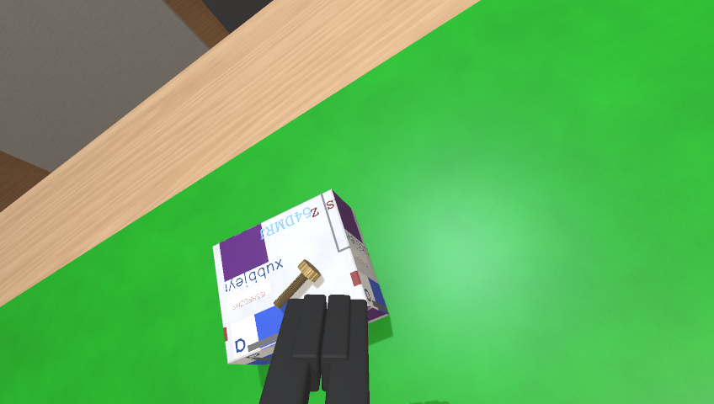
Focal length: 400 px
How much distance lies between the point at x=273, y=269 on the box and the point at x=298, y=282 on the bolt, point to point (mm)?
24 mm
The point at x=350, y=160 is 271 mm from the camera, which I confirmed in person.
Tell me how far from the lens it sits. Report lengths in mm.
271 mm
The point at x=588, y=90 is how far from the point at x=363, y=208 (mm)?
149 mm
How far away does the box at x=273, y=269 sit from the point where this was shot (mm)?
217 mm
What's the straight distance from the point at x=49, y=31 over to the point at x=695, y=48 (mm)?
1653 mm
